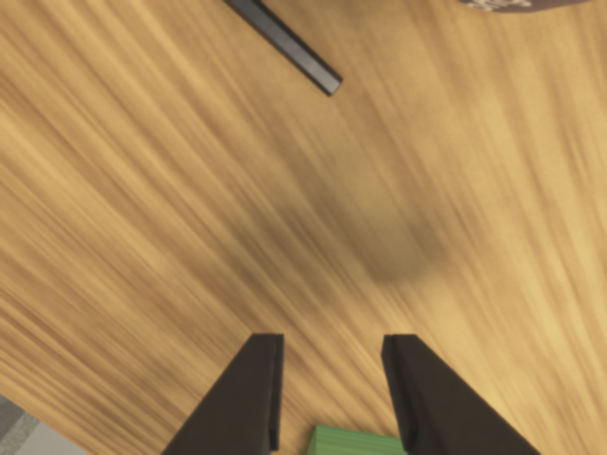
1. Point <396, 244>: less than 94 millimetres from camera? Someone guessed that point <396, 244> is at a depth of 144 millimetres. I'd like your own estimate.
no
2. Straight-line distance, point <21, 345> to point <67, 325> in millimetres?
29 millimetres
